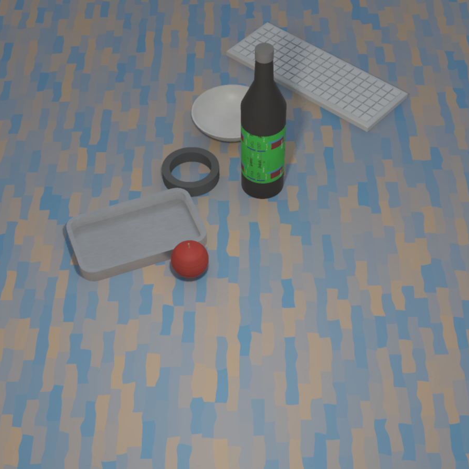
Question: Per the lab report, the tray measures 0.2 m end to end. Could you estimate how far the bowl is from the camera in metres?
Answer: 1.6 m from the camera.

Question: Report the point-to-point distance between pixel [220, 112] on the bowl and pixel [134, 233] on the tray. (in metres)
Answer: 0.3 m

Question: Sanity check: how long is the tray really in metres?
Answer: It's 0.2 m long.

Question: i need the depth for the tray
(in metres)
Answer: Depth: 1.4 m.

